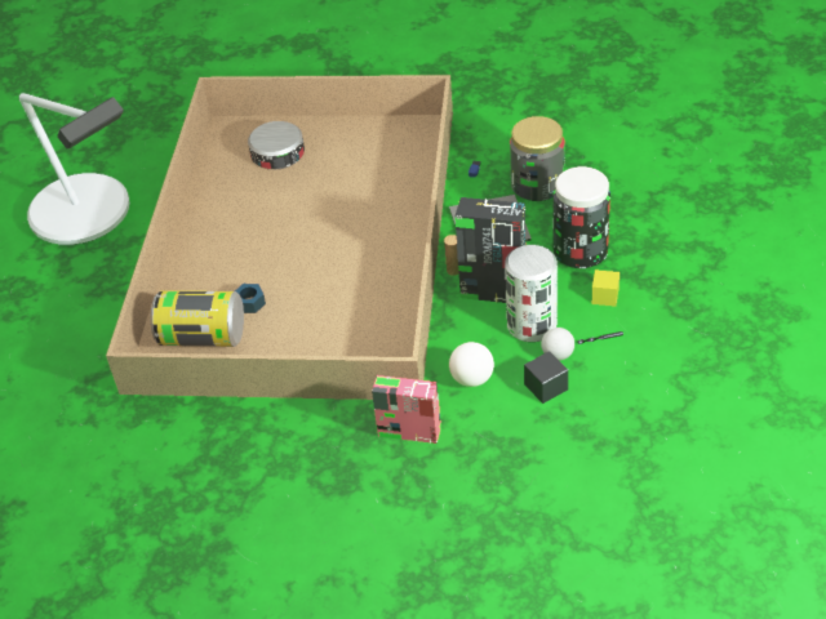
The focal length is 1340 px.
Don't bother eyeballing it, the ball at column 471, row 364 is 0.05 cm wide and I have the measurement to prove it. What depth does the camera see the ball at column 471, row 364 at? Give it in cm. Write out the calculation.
0.05 cm can't be right, so I'll go by the picture.
Actual span: about 5.4 cm
Endpoints: (449, 364), (492, 364)
Span in pixels = 492 - 449 = 43 px
Depth = focal length * actual span / span in pixels = 1340 * 5.4 / 43 = 168.3 cm
